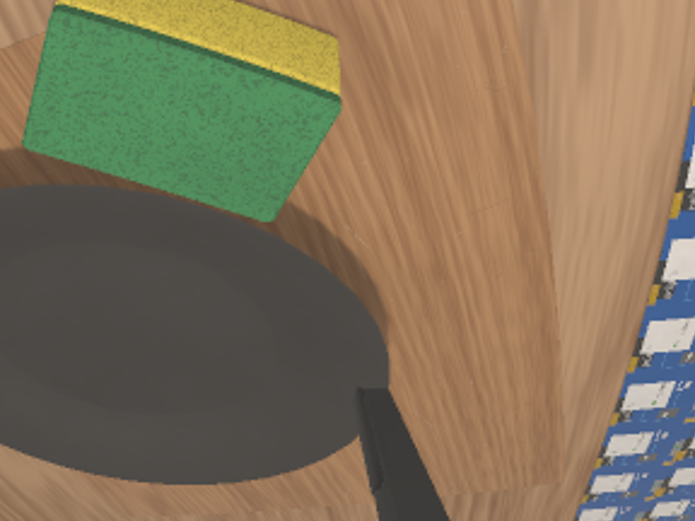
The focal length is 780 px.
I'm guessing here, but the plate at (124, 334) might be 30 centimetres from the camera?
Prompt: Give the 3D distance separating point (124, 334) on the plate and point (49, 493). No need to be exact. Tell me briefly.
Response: 26 centimetres

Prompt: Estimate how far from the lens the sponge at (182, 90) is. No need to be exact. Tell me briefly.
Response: It's about 22 centimetres away.

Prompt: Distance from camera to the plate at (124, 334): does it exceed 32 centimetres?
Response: Yes.

